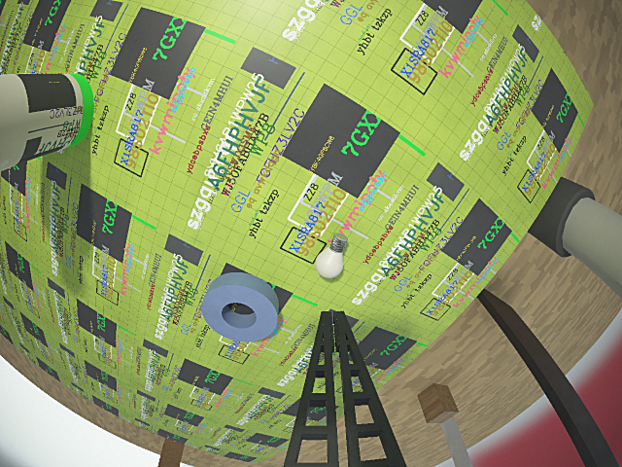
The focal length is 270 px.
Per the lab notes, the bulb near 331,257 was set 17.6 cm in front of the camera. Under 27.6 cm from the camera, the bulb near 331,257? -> Yes
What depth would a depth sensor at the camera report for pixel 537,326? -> 130.1 cm
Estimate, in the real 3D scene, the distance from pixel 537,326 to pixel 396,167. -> 200.4 cm
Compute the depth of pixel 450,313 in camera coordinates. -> 22.9 cm
